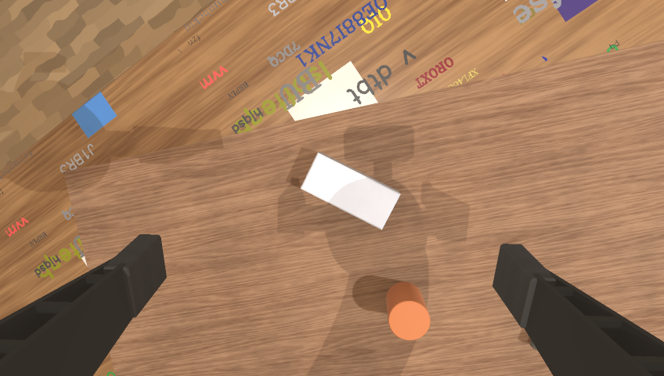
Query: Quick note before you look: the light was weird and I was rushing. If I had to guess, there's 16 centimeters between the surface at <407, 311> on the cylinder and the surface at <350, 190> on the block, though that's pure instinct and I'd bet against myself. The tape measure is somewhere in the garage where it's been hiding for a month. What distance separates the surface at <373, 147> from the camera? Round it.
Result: 37 centimeters
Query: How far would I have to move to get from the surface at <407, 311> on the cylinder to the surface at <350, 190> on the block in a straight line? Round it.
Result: 12 centimeters
